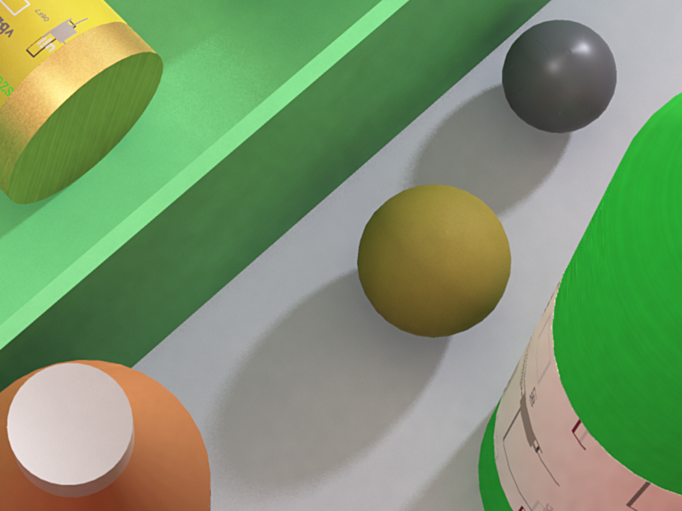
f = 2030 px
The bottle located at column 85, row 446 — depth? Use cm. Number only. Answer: 48
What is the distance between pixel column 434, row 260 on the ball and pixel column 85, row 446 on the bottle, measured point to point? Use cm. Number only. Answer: 21
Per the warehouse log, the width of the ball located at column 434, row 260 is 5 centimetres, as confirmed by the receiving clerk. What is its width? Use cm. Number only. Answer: 5
